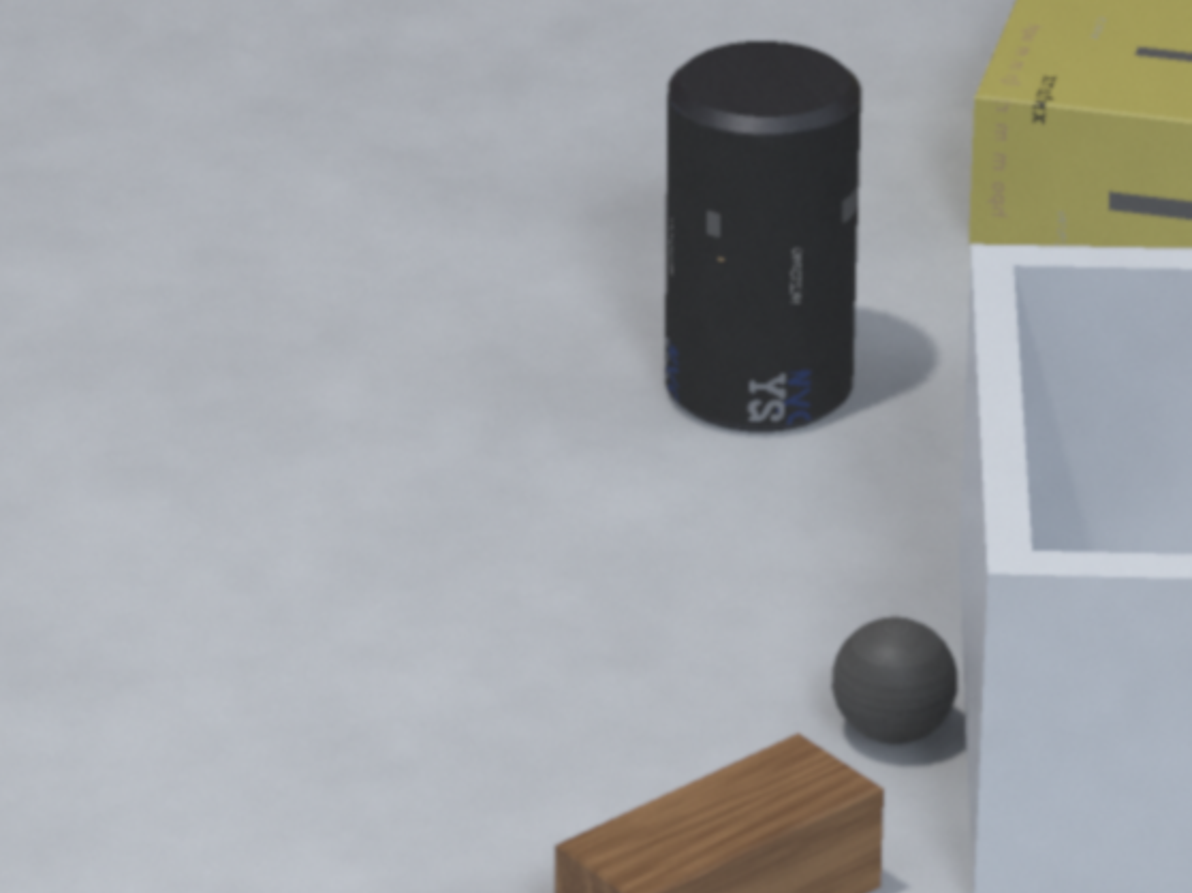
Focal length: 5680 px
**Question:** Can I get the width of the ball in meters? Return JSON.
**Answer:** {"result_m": 0.04}

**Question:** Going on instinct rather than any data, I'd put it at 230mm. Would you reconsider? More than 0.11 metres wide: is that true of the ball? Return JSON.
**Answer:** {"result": false}

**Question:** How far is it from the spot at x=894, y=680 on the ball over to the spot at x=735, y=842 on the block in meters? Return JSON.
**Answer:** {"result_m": 0.11}

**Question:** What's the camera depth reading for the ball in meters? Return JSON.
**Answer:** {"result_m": 1.76}

